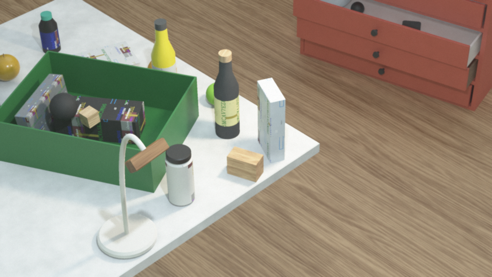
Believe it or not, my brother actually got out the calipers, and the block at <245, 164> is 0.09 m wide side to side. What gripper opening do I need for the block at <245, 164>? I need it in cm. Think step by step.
Real span ≈ 9.0 cm (as stated)
No estimate is needed, so the answer is 9.0 cm.
